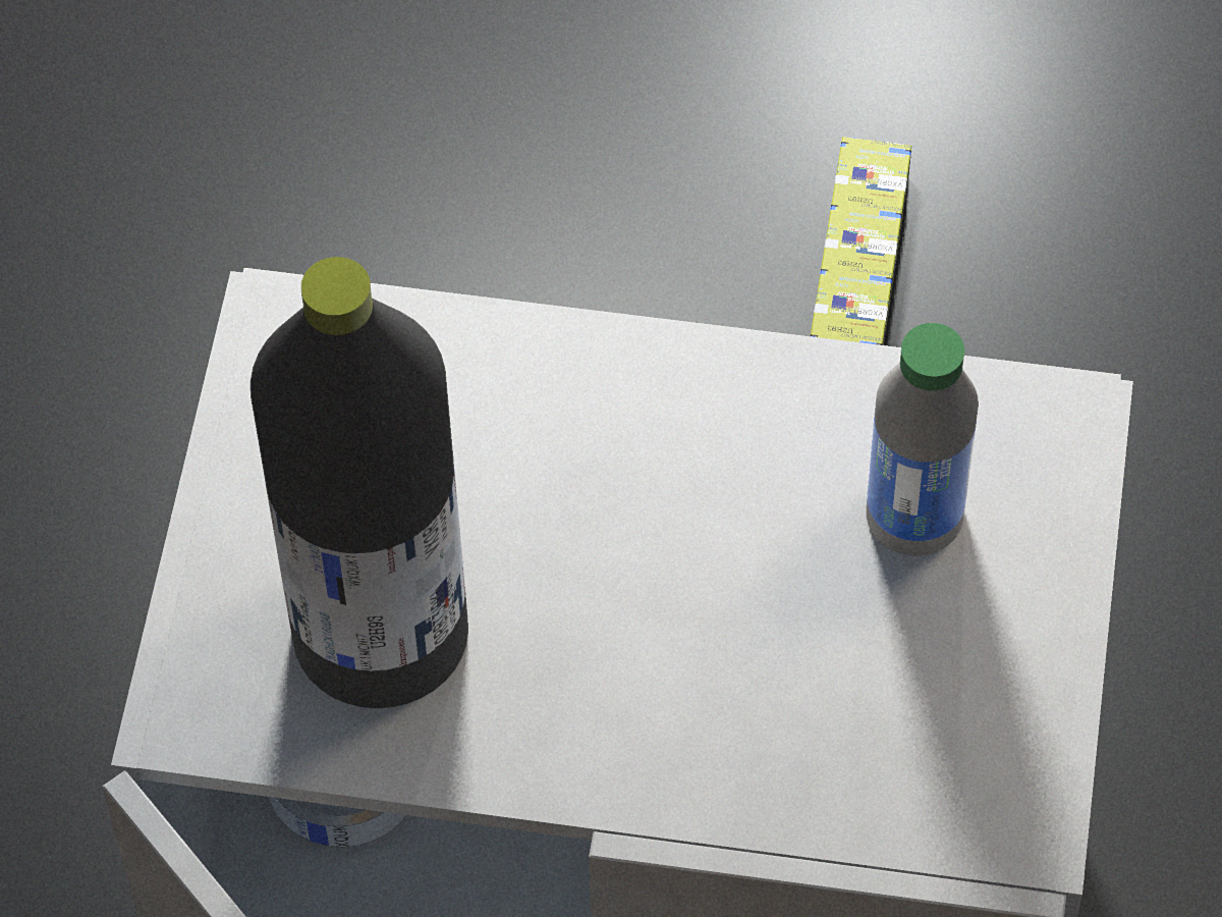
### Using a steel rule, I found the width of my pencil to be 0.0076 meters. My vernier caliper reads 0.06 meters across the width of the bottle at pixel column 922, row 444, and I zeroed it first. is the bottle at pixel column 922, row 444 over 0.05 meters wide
yes

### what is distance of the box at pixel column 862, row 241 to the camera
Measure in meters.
3.18 meters

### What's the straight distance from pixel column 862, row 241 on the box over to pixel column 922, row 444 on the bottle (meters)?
0.9 meters

